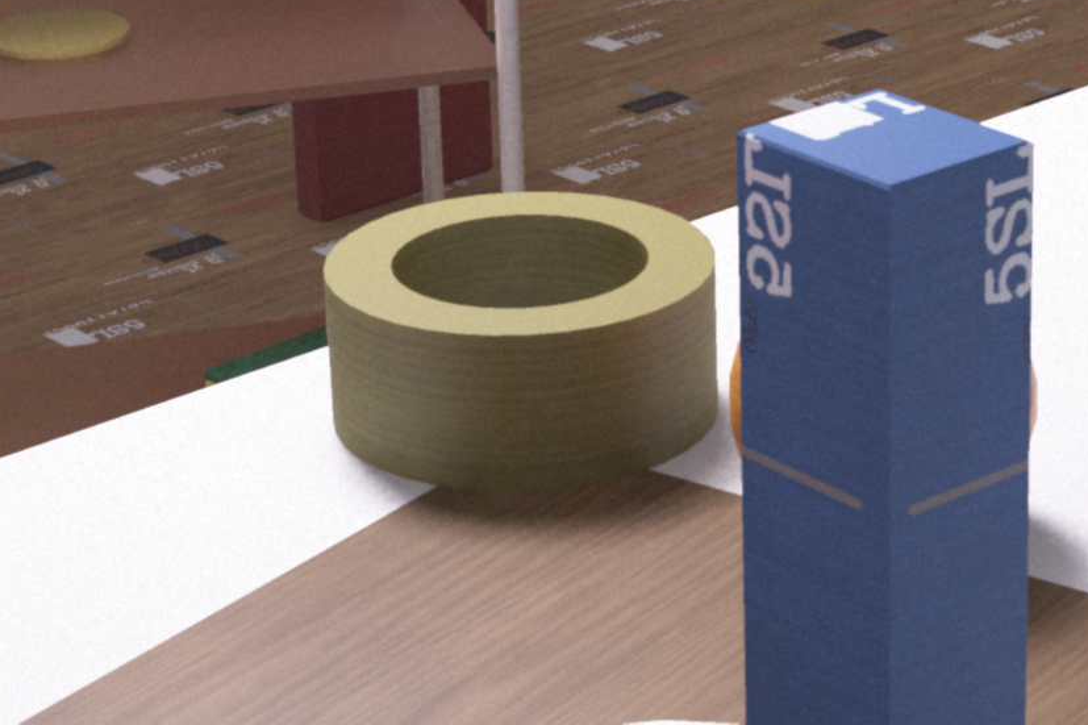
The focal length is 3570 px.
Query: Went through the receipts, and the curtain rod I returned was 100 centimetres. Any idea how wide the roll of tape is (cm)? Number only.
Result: 11.3
